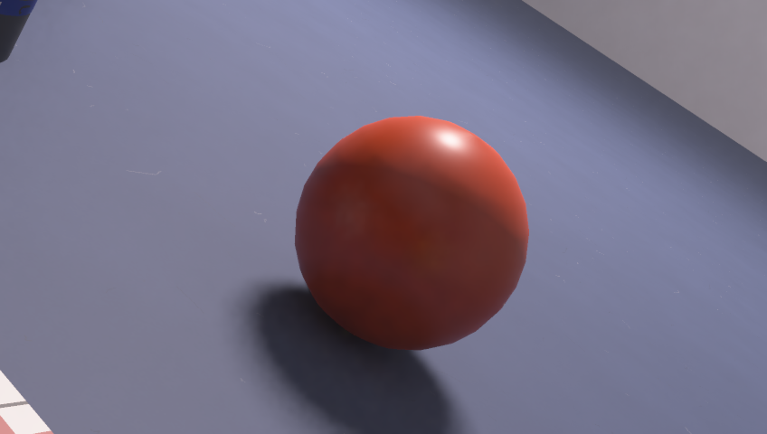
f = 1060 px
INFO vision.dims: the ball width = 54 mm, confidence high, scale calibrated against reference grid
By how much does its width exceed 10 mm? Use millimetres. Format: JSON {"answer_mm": 44}
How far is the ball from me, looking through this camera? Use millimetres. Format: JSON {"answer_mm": 230}
